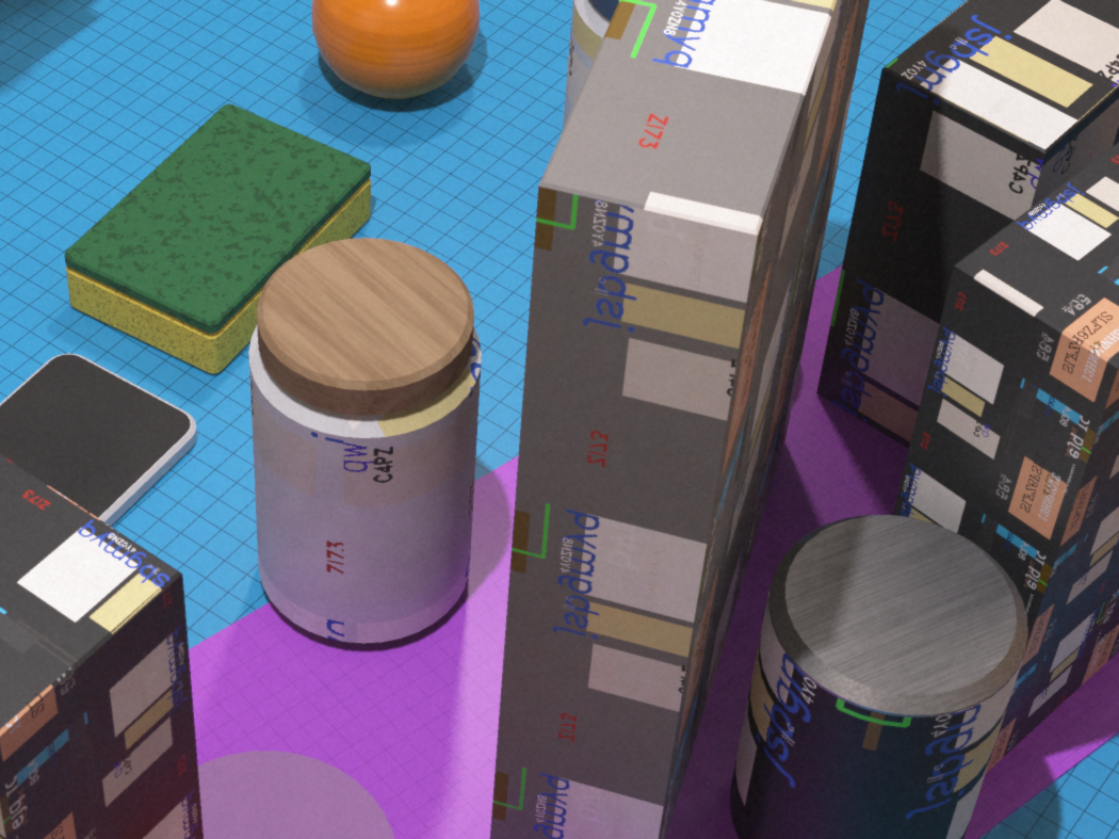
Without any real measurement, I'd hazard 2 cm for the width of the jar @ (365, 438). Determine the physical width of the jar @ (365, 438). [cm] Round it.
~7 cm
